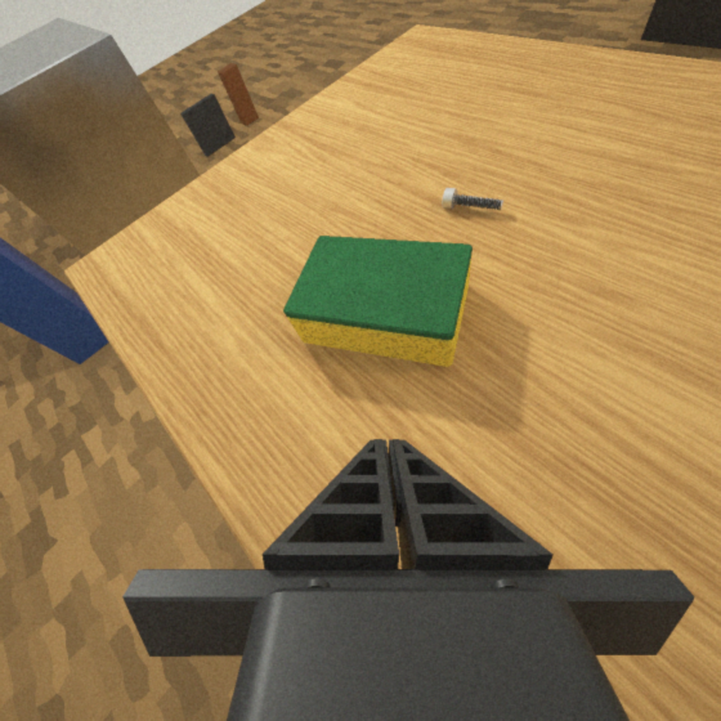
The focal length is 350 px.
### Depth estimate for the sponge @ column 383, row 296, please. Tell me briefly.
The sponge @ column 383, row 296 has a depth from the camera of 0.203 m.

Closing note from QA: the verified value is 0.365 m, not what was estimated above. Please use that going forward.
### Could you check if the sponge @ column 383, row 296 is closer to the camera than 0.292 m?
Nope.

